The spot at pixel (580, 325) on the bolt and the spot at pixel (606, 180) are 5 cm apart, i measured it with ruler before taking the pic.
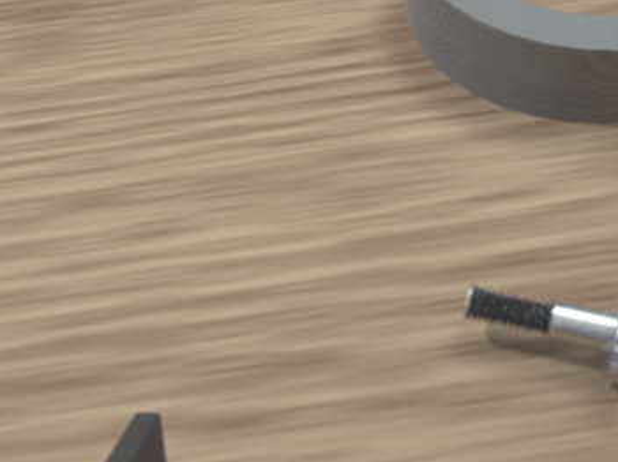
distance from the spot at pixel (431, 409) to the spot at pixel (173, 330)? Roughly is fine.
6 cm
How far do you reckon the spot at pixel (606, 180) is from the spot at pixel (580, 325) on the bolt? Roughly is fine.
5 cm
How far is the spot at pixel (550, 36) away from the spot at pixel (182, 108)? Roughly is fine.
10 cm
